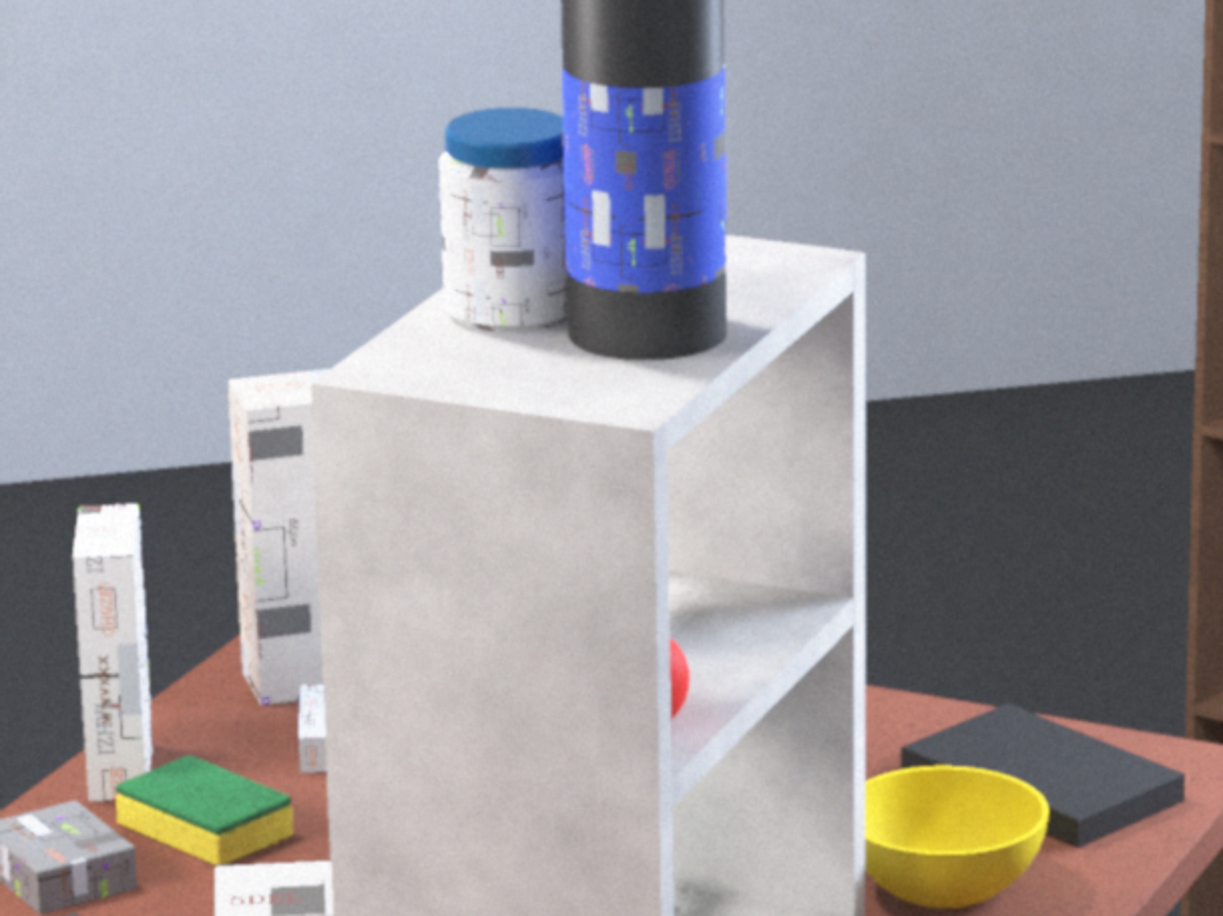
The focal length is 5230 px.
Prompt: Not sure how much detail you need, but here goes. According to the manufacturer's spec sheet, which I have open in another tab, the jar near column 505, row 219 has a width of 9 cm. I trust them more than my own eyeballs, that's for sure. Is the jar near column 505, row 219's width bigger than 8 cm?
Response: yes

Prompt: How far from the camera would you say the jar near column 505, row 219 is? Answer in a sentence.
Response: The distance from the camera to the jar near column 505, row 219 is 380 cm.

